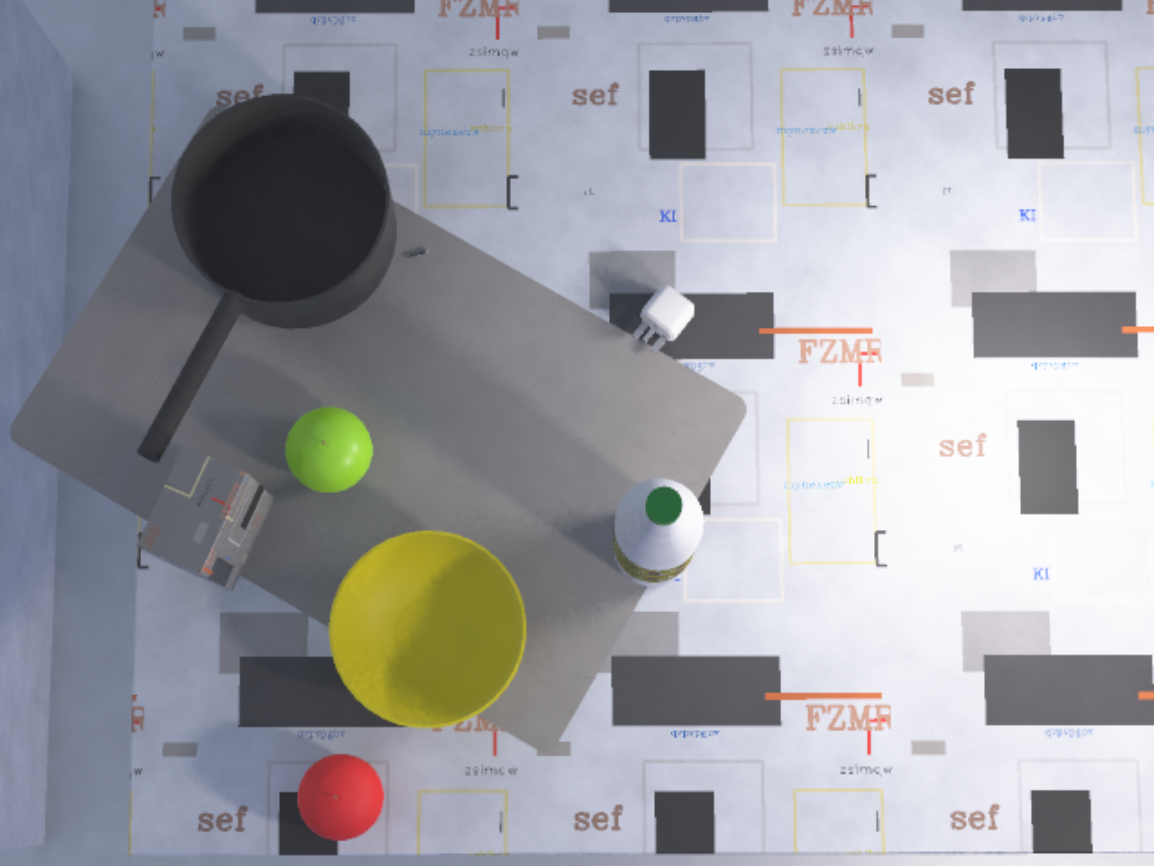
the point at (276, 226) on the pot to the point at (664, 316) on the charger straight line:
0.39 metres
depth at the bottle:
1.78 metres
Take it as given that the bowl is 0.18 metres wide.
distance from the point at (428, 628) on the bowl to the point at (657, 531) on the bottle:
0.33 metres
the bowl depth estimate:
2.03 metres
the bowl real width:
0.18 metres
